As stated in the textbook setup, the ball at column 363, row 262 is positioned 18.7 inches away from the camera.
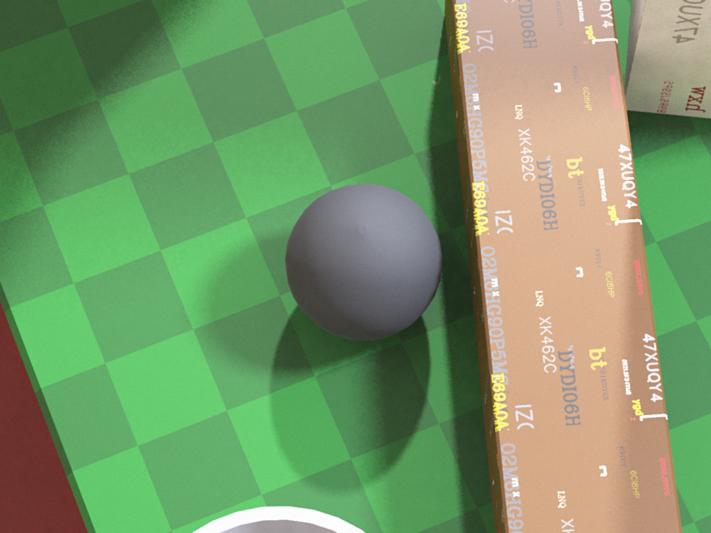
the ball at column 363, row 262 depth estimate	18.7 inches
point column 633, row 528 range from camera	17.8 inches
